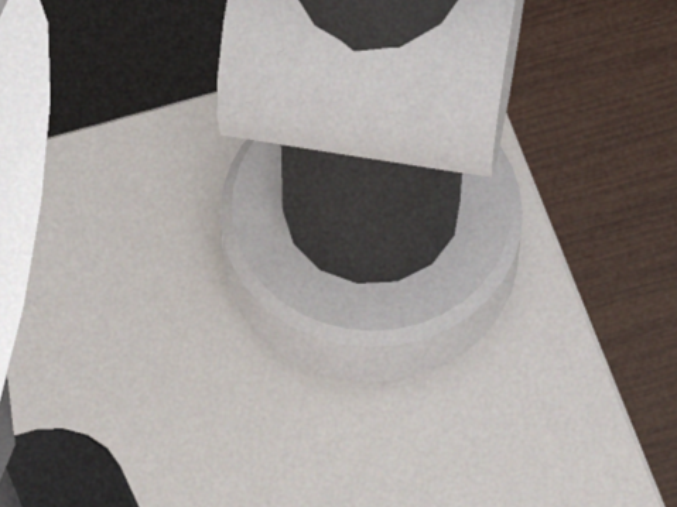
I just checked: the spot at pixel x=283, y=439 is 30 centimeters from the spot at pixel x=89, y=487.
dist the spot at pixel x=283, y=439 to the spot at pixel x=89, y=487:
30 centimeters
